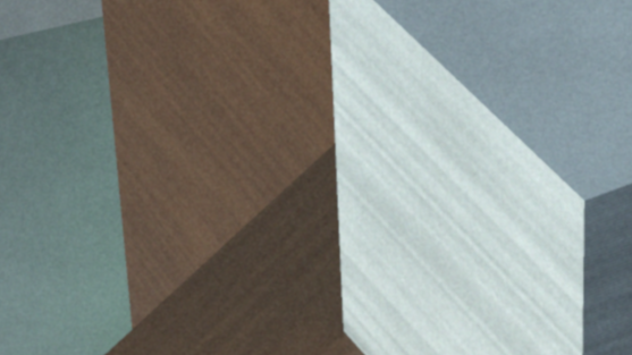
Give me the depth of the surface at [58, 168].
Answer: around 1.226 m
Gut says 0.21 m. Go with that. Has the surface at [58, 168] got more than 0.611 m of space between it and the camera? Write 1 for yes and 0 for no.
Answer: 1
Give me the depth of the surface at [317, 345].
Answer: around 0.373 m
